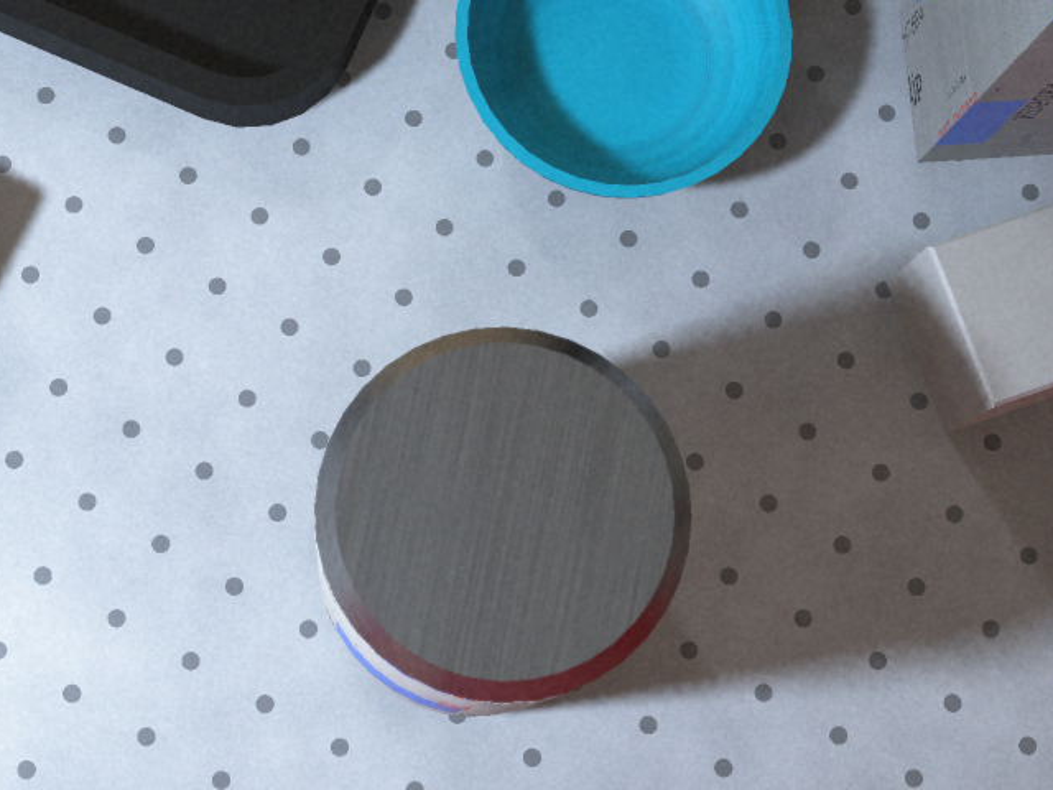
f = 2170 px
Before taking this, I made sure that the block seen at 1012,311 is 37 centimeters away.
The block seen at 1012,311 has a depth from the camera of 37 centimeters.
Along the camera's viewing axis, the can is 30.9 centimeters out.
